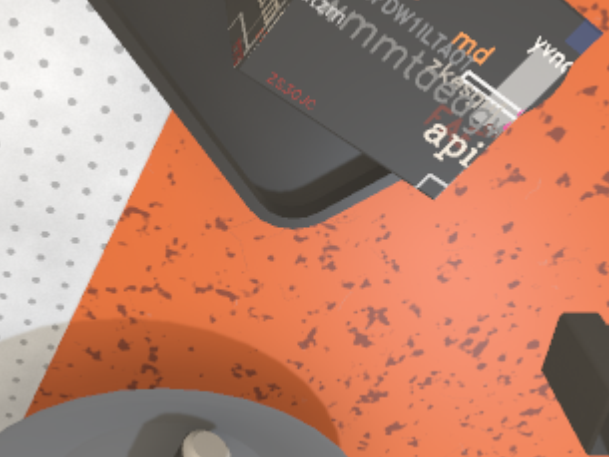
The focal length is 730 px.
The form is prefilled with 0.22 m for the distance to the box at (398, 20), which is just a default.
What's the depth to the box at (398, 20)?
0.175 m
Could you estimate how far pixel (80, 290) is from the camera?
0.283 m
